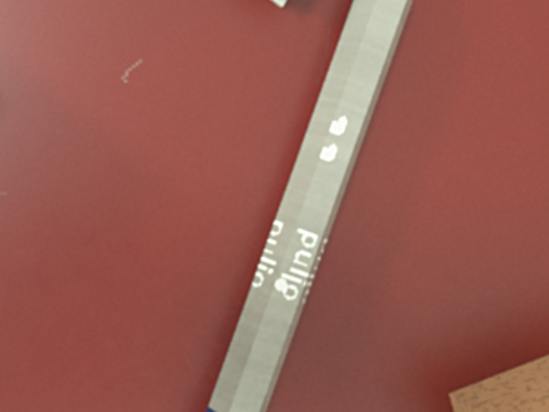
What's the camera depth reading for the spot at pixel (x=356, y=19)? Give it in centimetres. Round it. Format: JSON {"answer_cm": 15}
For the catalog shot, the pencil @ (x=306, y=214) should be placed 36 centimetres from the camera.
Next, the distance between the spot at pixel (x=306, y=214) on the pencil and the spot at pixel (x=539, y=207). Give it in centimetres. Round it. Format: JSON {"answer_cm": 5}
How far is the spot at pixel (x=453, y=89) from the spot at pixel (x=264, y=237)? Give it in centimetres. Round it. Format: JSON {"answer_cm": 5}
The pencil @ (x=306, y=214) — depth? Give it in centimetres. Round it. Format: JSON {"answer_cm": 14}
